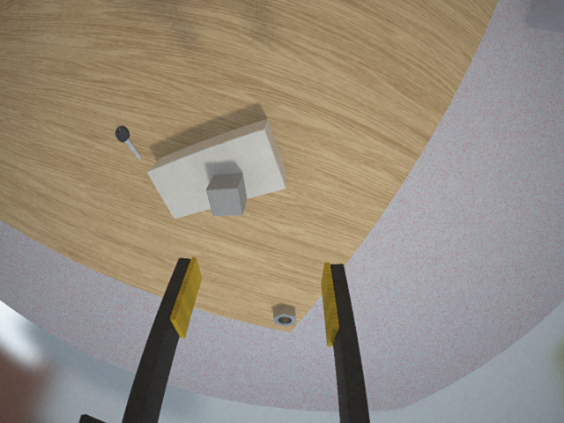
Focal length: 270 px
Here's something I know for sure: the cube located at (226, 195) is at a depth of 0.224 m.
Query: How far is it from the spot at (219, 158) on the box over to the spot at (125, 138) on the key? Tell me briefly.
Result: Straight line: 0.126 m.
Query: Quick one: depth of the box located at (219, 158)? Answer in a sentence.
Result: It's 0.235 m away.
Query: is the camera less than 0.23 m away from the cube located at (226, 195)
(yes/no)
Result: Yes
